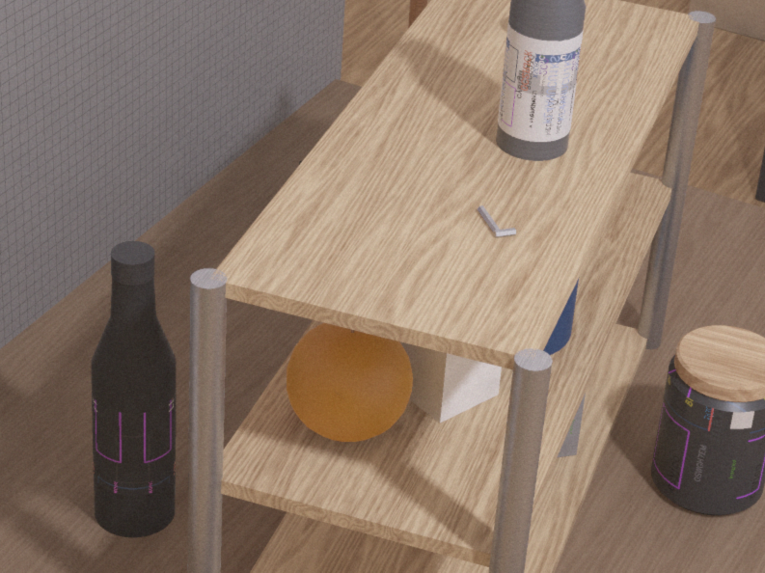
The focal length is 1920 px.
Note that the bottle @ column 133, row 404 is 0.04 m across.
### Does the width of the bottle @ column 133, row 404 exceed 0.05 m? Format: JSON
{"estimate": false}

